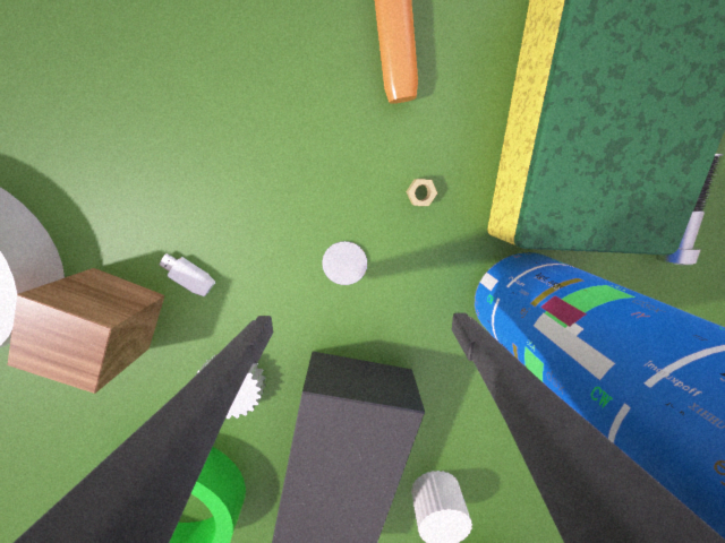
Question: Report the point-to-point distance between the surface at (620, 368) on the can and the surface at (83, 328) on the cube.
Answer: 202 millimetres.

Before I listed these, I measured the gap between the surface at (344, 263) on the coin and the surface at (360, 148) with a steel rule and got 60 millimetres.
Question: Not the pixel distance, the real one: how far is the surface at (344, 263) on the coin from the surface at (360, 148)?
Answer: 60 millimetres.

